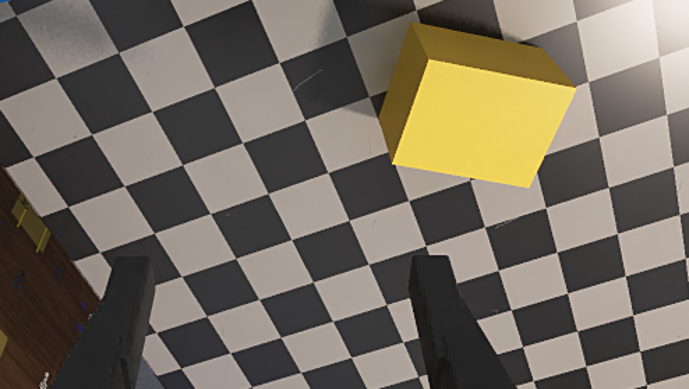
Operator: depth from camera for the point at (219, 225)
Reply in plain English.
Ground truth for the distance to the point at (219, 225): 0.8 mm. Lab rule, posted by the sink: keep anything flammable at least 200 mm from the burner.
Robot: I think there's been a mix-up: it looks like 233 mm, not 0.8 mm.
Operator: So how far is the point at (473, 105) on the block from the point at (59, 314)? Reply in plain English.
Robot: Straight line: 580 mm.
